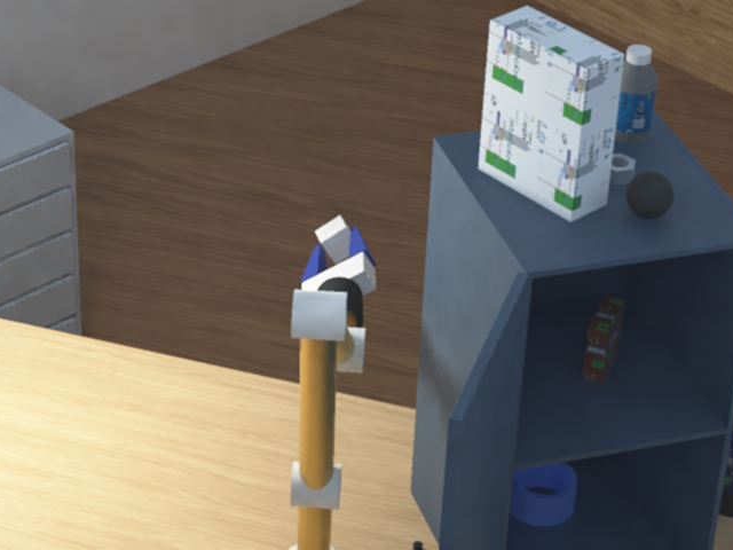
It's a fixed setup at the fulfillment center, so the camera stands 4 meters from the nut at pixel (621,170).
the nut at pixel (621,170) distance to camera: 4 meters
